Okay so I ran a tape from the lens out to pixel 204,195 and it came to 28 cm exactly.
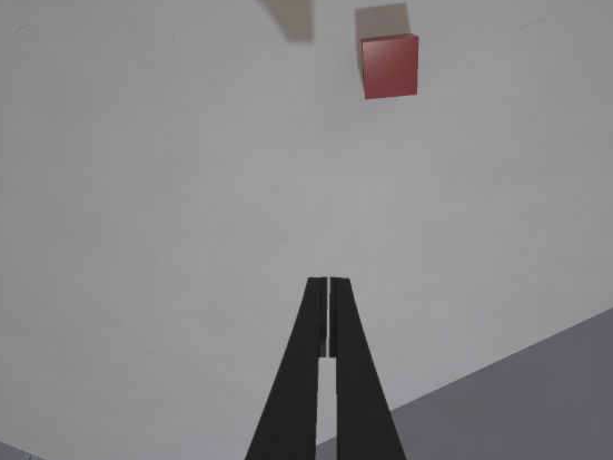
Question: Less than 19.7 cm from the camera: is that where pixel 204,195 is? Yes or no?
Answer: no

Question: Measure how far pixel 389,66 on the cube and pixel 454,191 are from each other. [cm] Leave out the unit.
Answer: 11.1

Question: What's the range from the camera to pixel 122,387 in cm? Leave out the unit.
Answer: 44.1

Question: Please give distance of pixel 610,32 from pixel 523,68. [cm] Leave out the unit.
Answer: 4.7

